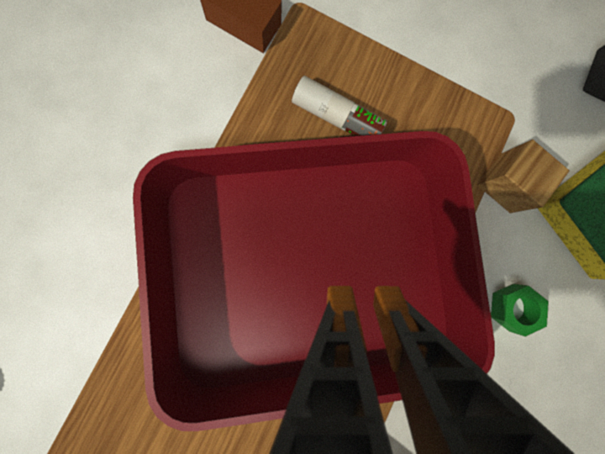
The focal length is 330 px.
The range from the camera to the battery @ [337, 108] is 24.1 centimeters.
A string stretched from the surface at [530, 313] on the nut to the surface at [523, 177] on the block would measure 10.3 centimeters.
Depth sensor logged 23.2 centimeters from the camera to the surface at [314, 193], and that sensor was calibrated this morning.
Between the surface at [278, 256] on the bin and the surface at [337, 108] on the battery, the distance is 10.6 centimeters.
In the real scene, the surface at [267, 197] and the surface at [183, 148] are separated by 6.8 centimeters, point to point.
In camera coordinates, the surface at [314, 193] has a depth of 23.2 centimeters.
